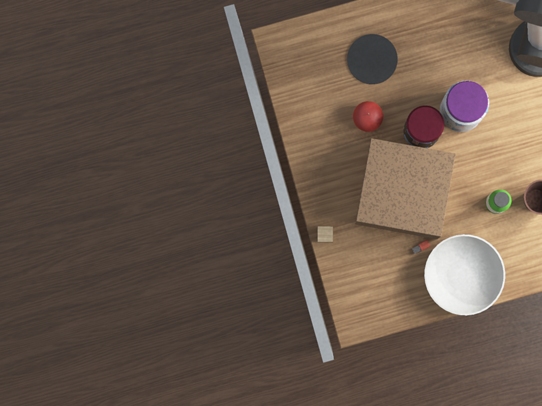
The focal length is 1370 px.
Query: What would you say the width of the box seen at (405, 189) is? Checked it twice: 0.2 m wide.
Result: 0.2 m, as you mentioned.
